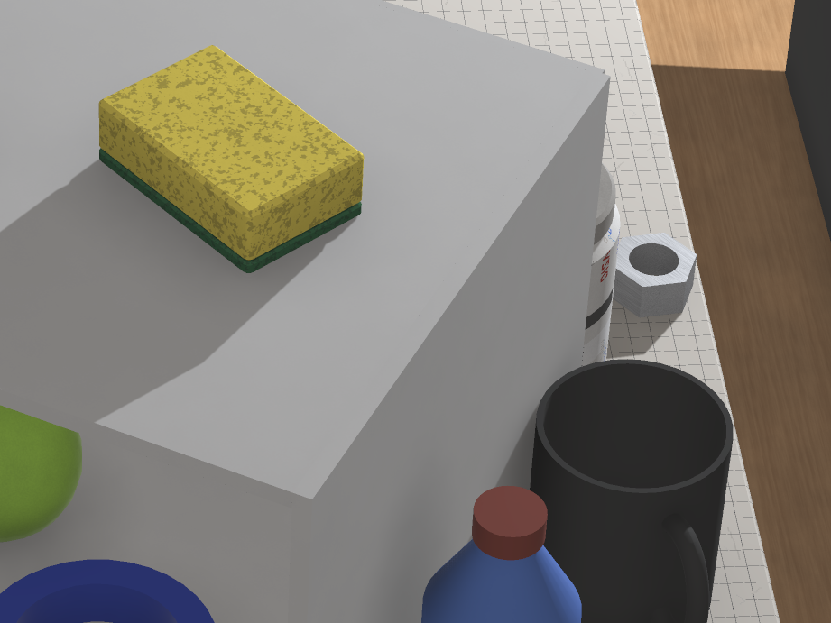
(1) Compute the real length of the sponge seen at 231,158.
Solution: Approximately 0.1 meters.
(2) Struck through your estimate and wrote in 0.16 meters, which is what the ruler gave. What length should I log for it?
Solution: It's 0.16 meters, as stated.
